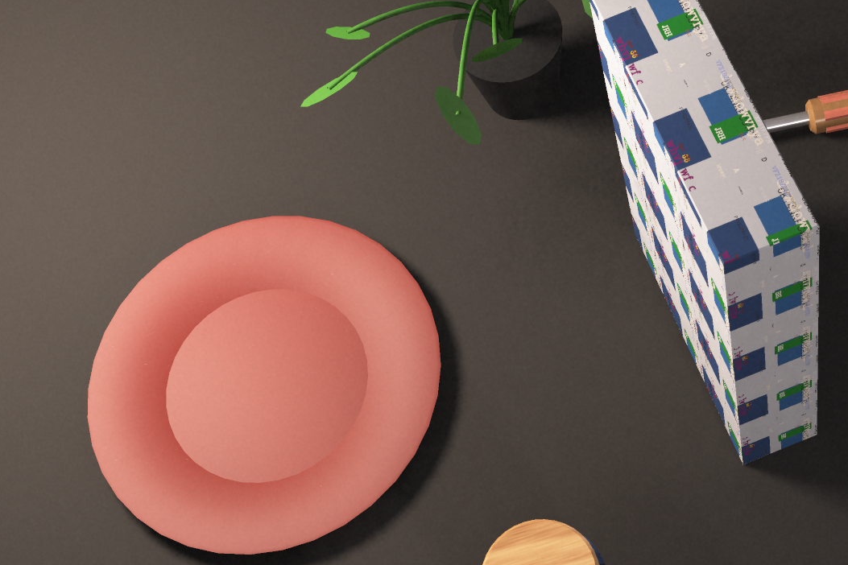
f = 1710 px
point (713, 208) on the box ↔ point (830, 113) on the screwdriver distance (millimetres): 361
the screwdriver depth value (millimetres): 1210
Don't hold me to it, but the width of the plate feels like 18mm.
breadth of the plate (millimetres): 257
